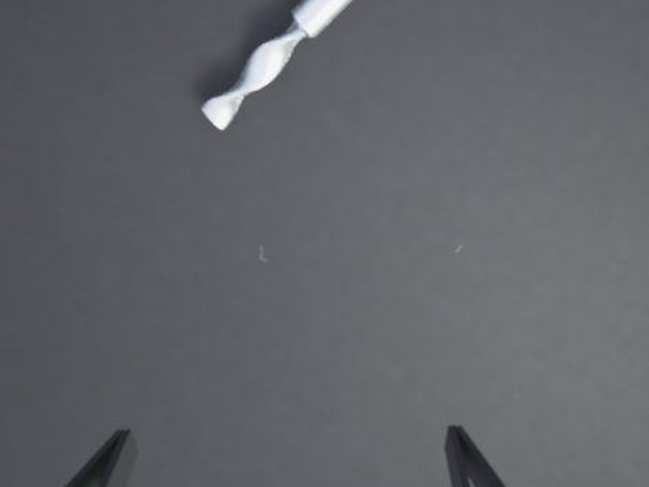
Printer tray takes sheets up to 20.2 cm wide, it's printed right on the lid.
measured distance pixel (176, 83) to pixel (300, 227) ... 7 cm
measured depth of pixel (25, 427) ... 27.8 cm
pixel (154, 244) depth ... 21.4 cm
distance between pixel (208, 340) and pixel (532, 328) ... 15.3 cm
